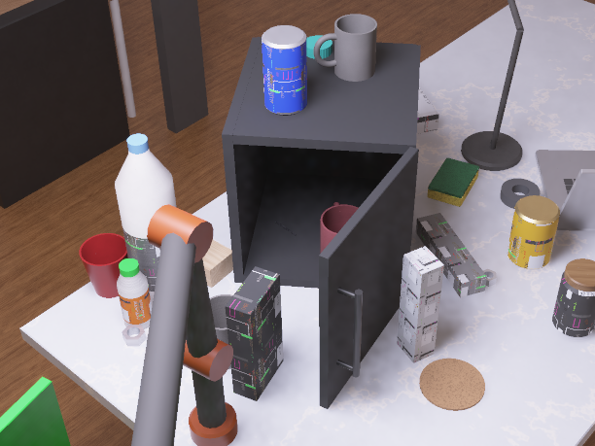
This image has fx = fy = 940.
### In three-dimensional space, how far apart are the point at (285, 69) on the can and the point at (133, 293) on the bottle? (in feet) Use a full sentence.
The direct distance between the point at (285, 69) on the can and the point at (133, 293) on the bottle works out to 1.4 feet.

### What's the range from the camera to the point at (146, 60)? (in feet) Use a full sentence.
The range from the camera to the point at (146, 60) is 11.2 feet.

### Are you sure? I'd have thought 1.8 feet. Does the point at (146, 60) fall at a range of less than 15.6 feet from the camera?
yes

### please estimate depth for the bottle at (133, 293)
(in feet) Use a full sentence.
Along the camera's viewing axis, the bottle at (133, 293) is 4.8 feet out.

